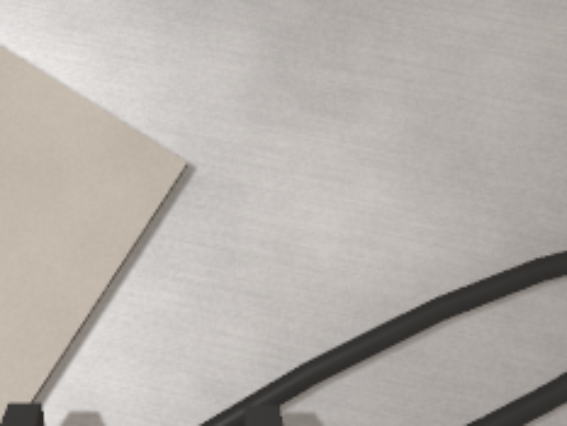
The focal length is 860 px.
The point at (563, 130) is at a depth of 171 millimeters.
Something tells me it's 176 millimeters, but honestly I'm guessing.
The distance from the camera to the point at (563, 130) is 171 millimeters.
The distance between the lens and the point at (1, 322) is 159 millimeters.
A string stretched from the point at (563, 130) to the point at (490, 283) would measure 34 millimeters.
